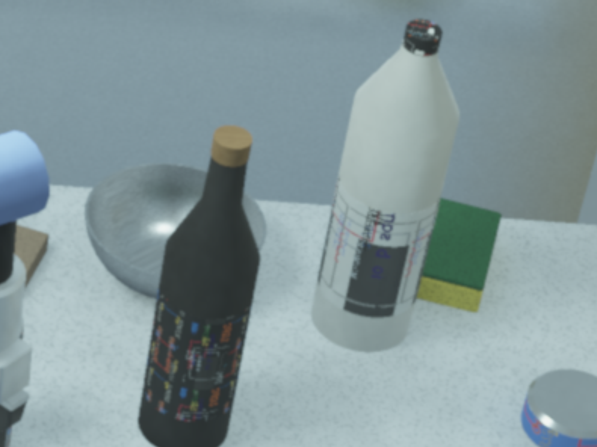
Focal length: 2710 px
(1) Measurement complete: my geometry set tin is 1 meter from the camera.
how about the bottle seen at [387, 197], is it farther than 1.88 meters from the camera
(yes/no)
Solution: yes
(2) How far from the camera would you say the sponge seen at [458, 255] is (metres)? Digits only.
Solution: 2.43
